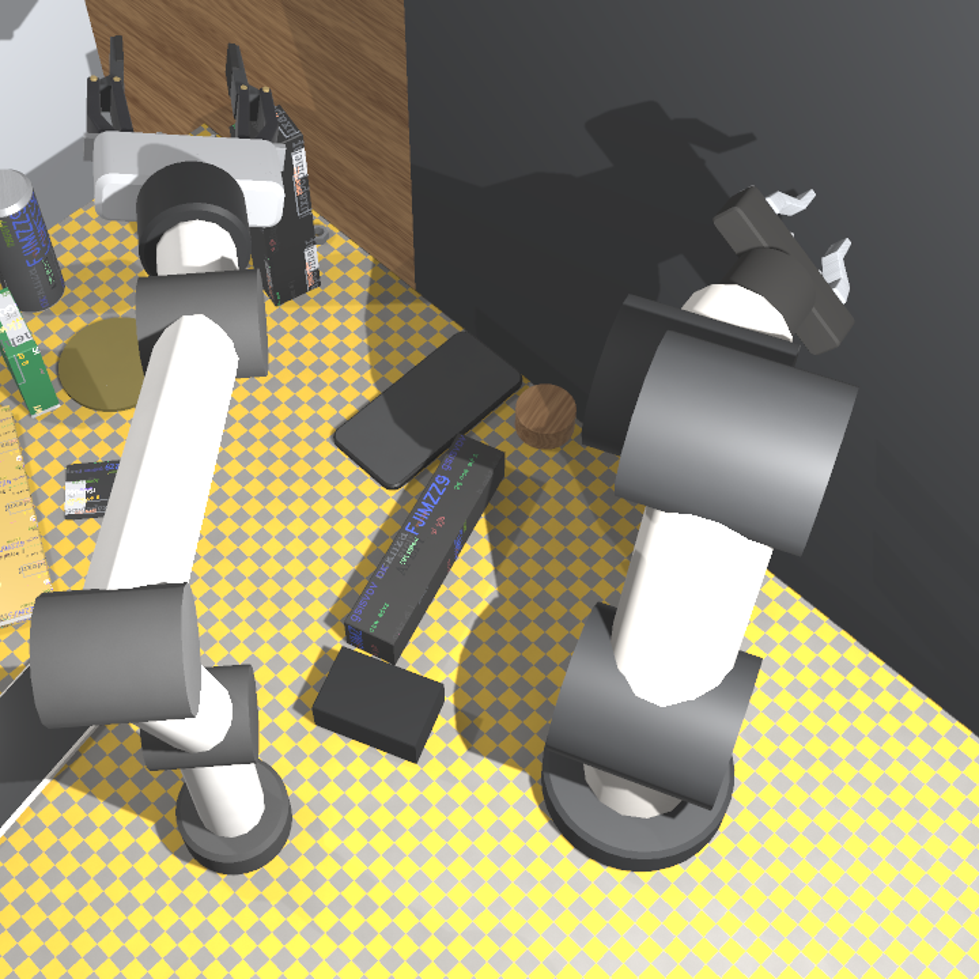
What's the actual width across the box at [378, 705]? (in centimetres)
About 6.2 cm
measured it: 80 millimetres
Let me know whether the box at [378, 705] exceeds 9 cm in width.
No
